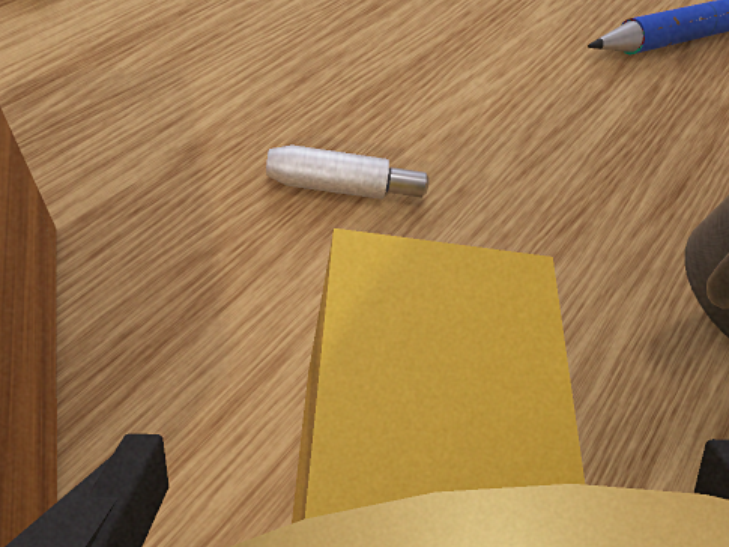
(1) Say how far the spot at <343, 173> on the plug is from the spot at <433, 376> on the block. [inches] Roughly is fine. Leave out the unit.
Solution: 4
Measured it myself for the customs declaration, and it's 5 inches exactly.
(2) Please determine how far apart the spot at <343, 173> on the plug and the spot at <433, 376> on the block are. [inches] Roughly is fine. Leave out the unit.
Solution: 5
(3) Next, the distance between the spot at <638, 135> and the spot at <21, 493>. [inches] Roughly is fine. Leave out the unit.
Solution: 11
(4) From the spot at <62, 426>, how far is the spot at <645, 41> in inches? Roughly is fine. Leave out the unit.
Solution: 12
